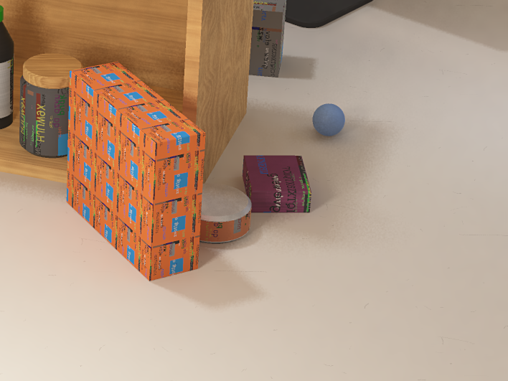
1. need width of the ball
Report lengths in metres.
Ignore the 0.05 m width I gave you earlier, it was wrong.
0.04
